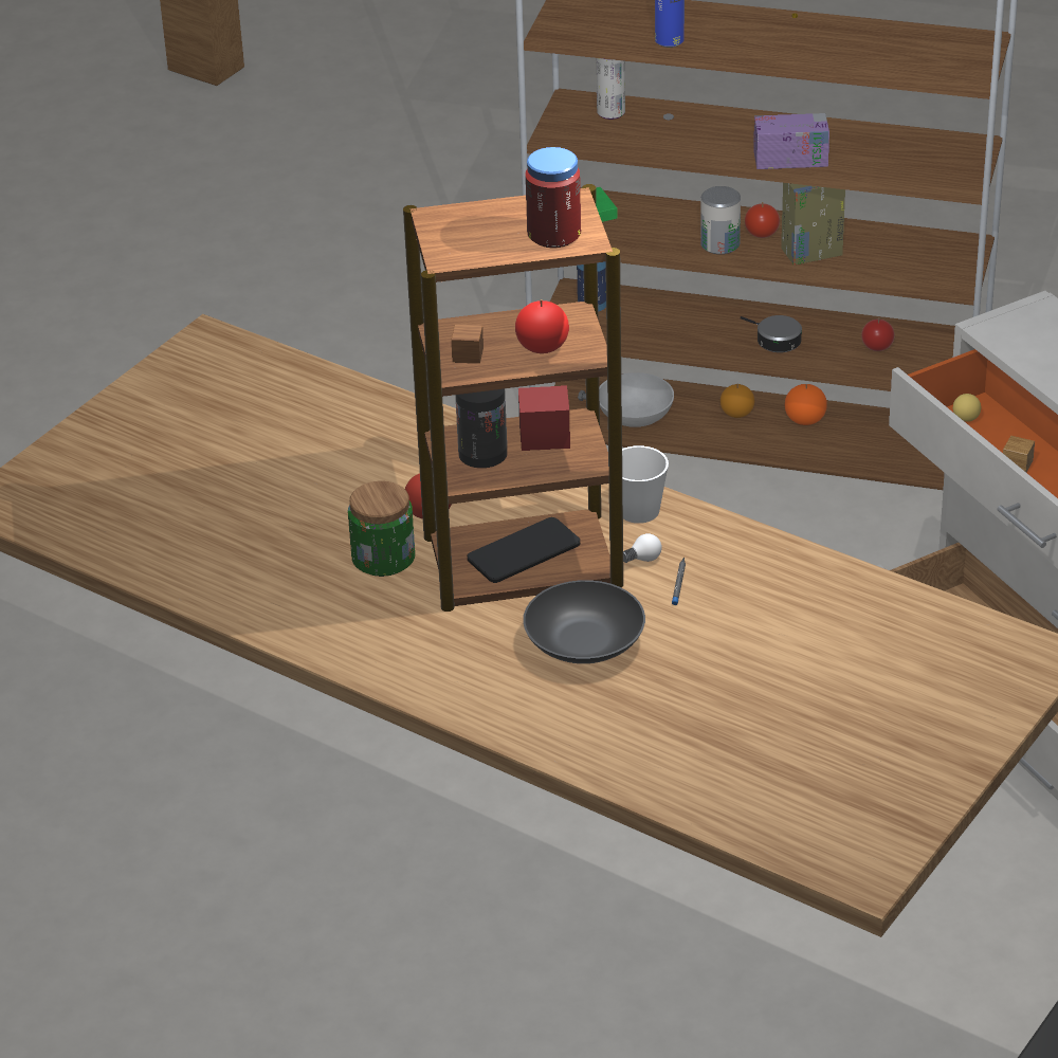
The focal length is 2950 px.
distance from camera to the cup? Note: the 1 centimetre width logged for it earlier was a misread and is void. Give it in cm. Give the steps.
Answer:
Real size ≈ 5.7 cm
Edges: (623, 484), (663, 484)
Size in the image = 663 - 623 = 40 px
Depth = focal length · real size / size in the image = 2950 · 5.7 / 40 = 420.4 cm
